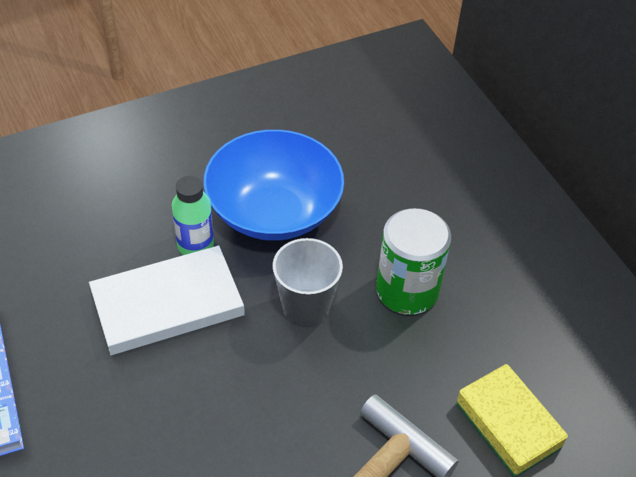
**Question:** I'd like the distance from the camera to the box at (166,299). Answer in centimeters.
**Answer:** ~107.5 cm.

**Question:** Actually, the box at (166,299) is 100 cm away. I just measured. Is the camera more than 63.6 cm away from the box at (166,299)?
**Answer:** Yep.

